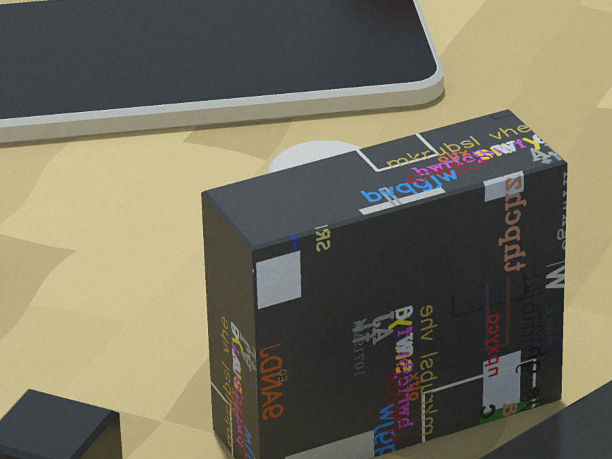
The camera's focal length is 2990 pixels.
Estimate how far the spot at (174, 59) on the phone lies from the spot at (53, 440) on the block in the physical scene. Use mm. About 212 millimeters
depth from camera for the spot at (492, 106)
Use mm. About 873 millimeters
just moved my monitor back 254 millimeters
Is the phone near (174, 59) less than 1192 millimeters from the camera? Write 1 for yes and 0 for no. 1
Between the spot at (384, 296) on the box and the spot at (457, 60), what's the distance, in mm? About 204 millimeters
